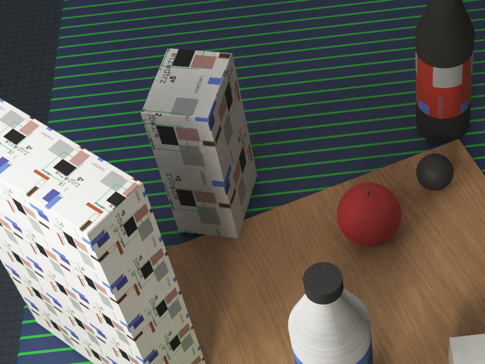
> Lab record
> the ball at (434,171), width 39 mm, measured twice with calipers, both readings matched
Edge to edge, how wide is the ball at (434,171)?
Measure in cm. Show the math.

True size = 3.9 cm (given)
No estimate is needed, so the answer is 3.9 cm.
